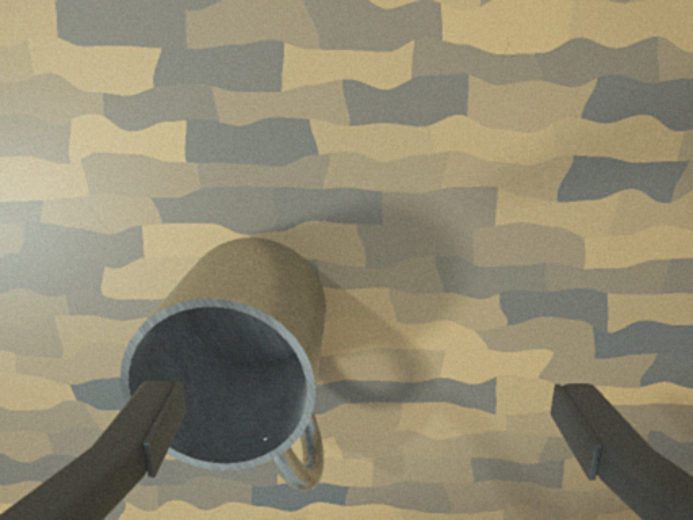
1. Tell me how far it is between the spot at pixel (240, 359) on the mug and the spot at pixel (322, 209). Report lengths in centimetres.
approximately 8.7 cm
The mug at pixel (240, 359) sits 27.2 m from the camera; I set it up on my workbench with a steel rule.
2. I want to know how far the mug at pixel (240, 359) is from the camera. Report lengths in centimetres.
About 27.2 cm, going by the photo. Is 27.2 m a typo?
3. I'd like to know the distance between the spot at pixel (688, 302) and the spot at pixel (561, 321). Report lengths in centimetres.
approximately 6.1 cm
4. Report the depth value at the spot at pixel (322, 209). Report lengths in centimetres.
approximately 25.2 cm
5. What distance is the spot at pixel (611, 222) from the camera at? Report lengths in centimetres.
approximately 25.2 cm
